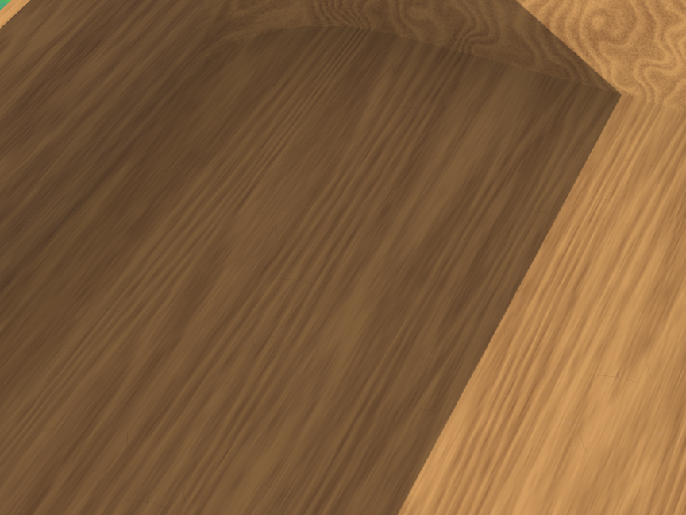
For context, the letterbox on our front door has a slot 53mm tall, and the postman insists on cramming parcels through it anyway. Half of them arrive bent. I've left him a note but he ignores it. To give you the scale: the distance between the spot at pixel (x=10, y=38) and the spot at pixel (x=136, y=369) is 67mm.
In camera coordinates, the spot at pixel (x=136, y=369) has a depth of 364mm.
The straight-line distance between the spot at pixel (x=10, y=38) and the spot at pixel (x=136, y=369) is 67mm.
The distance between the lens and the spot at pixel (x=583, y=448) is 353mm.
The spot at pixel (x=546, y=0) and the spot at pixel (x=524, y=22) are 9mm apart.
